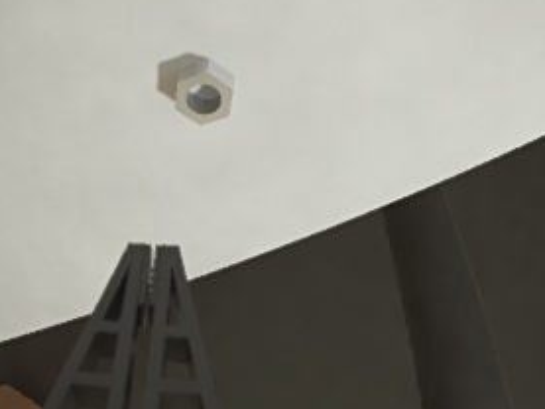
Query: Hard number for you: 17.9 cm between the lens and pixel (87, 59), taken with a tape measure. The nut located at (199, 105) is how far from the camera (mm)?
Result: 188
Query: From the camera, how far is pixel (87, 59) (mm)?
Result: 179
